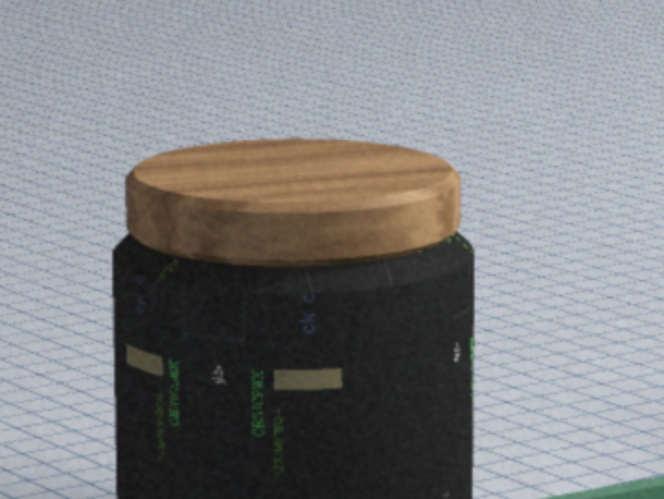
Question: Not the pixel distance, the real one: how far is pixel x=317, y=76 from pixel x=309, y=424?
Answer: Close to 721 mm.

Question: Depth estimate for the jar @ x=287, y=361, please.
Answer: 817 mm.

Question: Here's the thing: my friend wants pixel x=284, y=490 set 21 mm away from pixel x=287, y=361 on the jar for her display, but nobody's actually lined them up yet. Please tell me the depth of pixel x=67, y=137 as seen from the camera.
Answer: It's about 1403 mm away.

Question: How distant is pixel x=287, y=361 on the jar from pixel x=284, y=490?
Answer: I'd say 31 mm.

